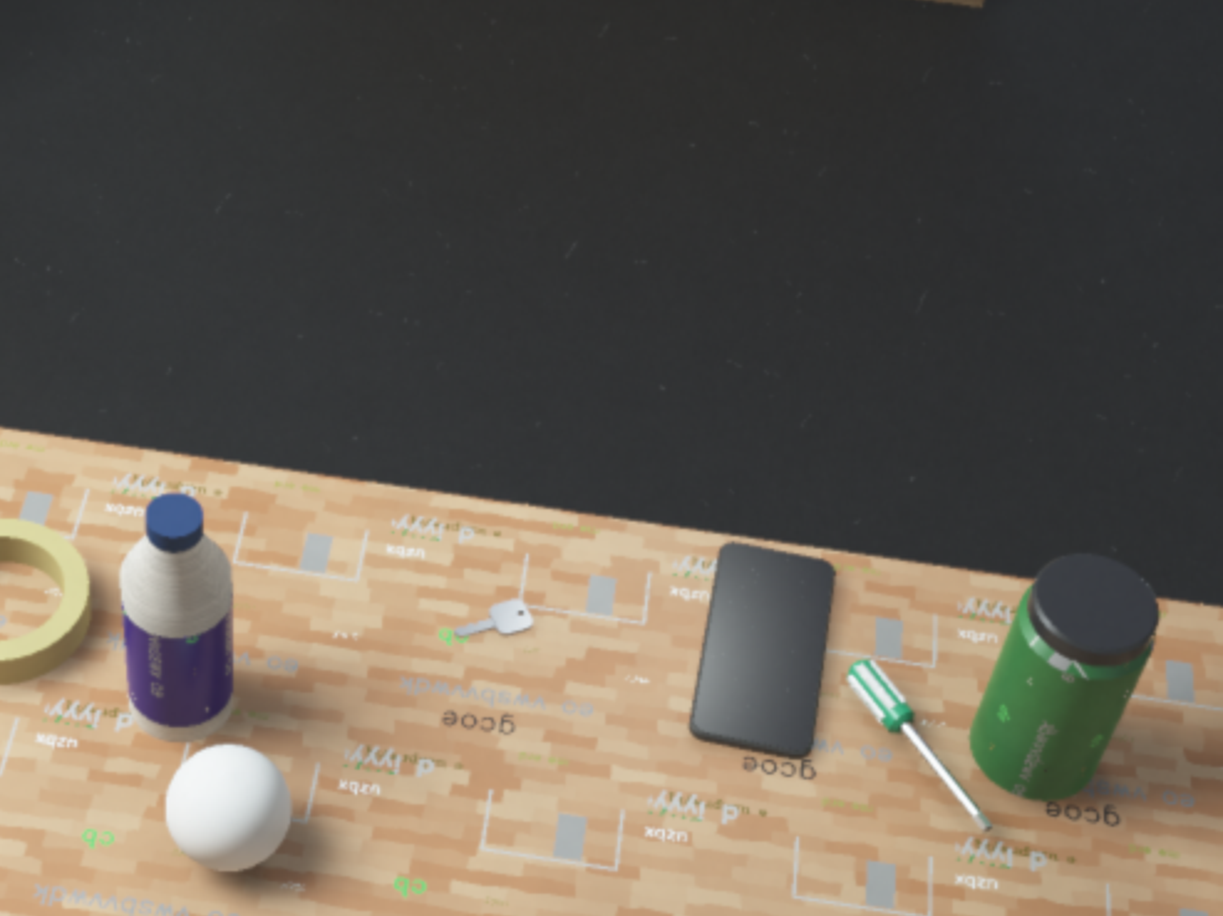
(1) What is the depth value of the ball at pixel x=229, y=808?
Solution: 1.27 m
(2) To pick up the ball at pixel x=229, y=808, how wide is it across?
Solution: 0.06 m
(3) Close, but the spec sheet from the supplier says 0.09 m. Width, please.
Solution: 0.09 m
